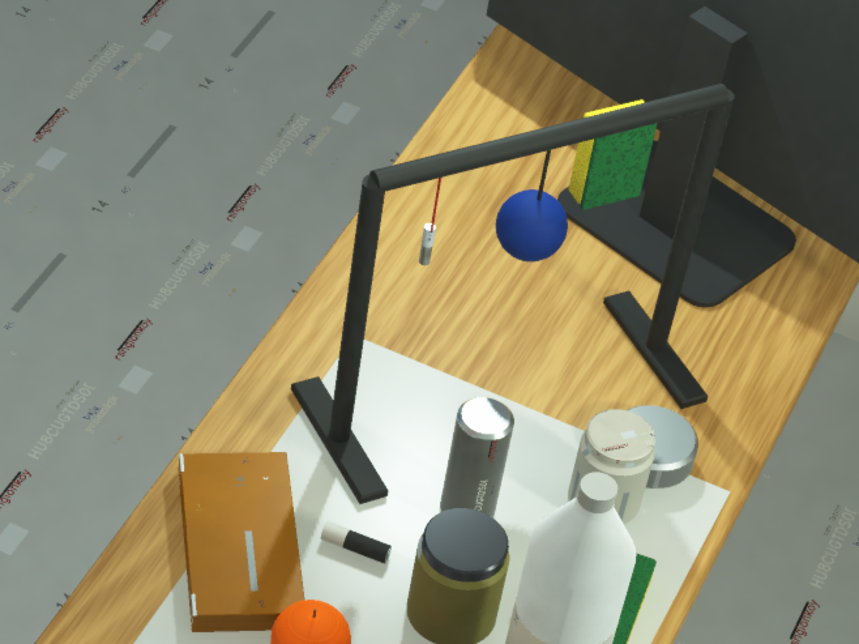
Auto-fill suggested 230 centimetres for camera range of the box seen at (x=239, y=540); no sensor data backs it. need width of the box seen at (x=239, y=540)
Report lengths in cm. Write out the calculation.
Depth ≈ 226.3 cm
Endpoints: (184, 545), (296, 536)
Size in pixels = sqrt((296 - 184)^2 + (545 - 536)^2) = 112 px
Focal length ≈ 2450 px
Real size = depth * size in pixels / focal length = 226.3 * 112 / 2450 = 10.3 cm
